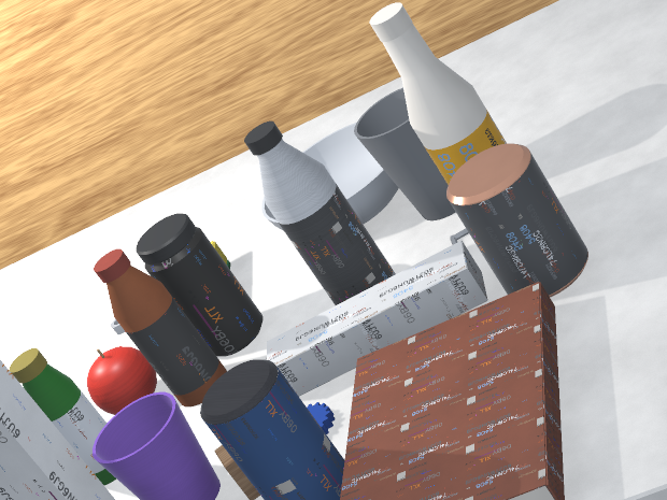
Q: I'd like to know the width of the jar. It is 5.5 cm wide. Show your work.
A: True size = 5.5 cm, as given
Answer: 5.5 cm
